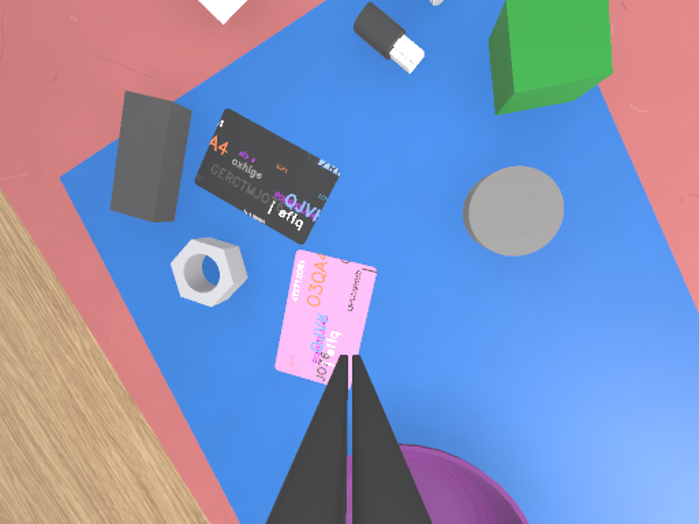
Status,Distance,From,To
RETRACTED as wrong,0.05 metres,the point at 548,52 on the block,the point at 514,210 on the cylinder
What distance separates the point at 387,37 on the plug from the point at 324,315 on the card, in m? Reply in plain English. About 0.167 metres apart.
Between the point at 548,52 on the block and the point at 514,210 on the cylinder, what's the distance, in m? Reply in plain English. roughly 0.072 metres
